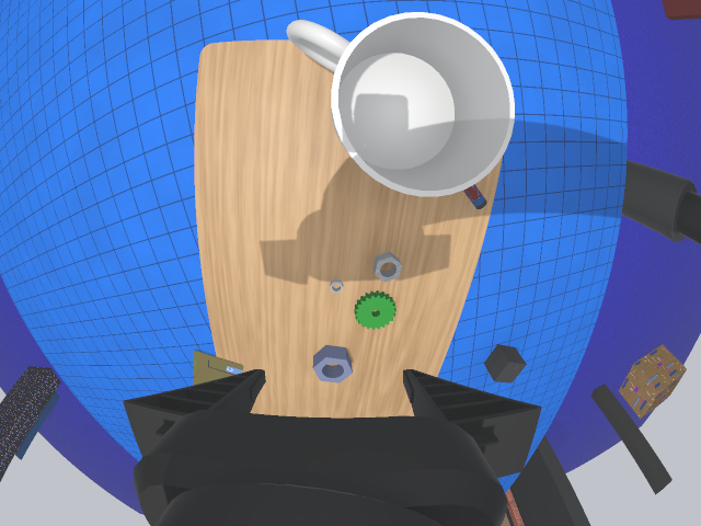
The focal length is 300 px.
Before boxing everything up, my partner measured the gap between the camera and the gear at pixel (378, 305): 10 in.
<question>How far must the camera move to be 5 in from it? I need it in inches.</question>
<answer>5 in.</answer>
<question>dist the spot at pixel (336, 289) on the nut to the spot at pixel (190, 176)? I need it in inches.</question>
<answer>Roughly 6 in.</answer>
